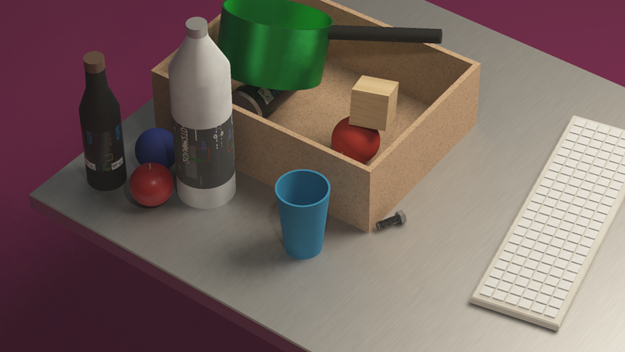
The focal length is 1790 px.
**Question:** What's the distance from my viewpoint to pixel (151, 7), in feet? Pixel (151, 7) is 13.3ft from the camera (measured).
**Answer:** 13.3ft.

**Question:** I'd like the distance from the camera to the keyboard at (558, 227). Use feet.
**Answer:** 8.6ft.

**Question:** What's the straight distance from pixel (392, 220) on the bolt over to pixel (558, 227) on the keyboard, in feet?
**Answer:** 0.8ft.

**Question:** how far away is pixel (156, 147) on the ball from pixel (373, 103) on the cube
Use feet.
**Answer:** 1.1ft.

